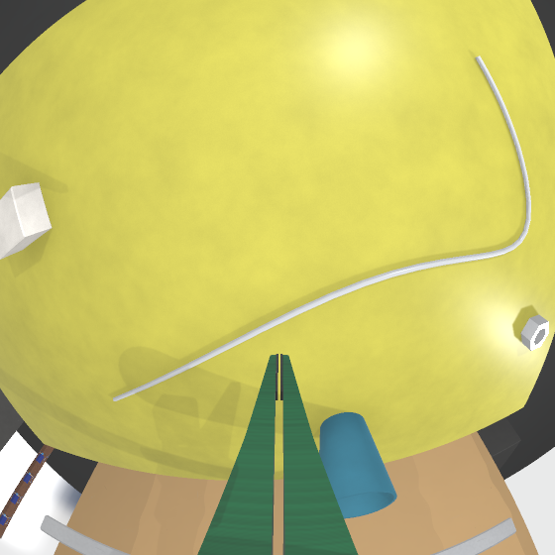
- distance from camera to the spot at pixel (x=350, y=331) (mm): 229
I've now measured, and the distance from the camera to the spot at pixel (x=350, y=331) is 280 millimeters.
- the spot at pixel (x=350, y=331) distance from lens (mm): 280
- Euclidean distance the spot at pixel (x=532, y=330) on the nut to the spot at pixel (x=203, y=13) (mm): 581
